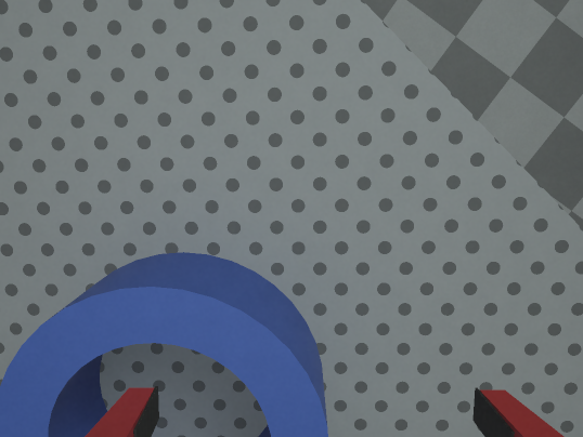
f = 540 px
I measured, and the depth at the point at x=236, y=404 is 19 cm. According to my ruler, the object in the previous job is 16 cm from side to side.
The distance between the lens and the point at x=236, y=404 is 19 cm.
